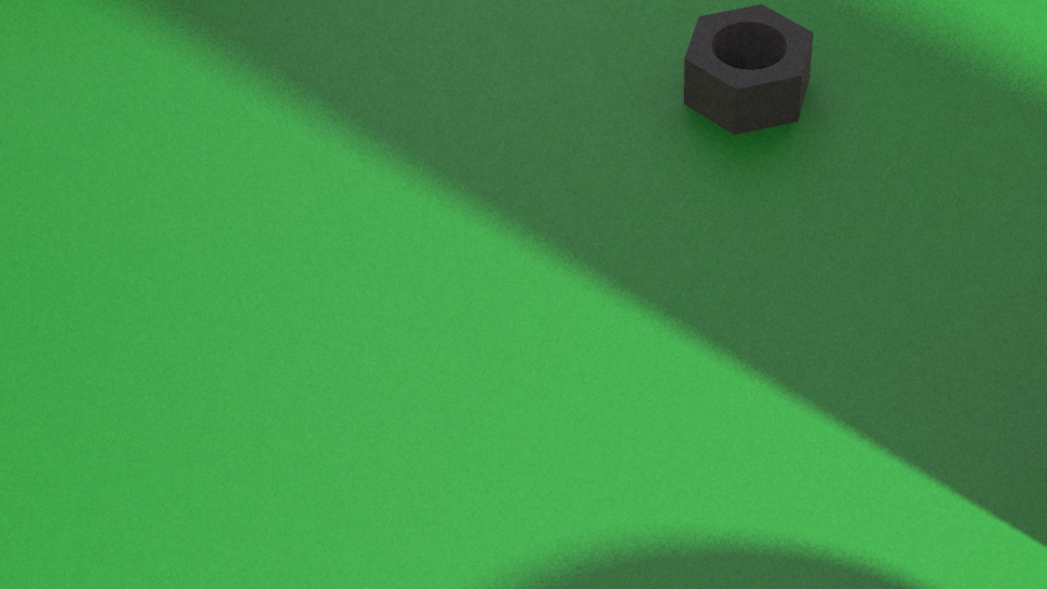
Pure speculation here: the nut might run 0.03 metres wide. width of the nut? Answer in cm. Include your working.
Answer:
Distance from the camera ≈ 26.8 cm
Edge pixels: (685, 64), (808, 74)
Apparent size = √((808 - 685)² + (74 - 64)²) = 123 px
Focal length ≈ 1670 px
Physical size = distance from the camera · apparent size / focal length = 26.8 · 123 / 1670 = 2.0 cm
